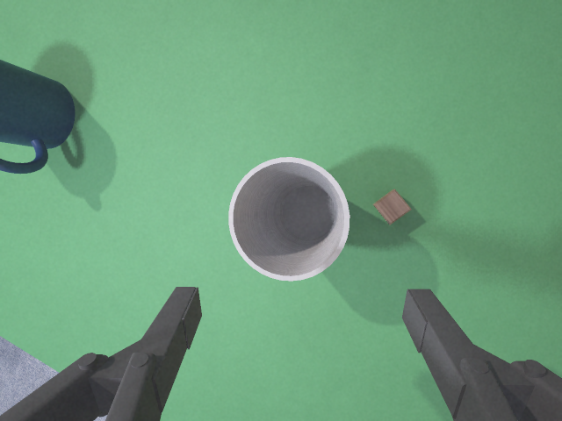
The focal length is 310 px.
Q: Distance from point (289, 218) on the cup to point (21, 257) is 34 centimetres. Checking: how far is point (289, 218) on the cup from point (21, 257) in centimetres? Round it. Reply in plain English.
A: I get 34 centimetres.
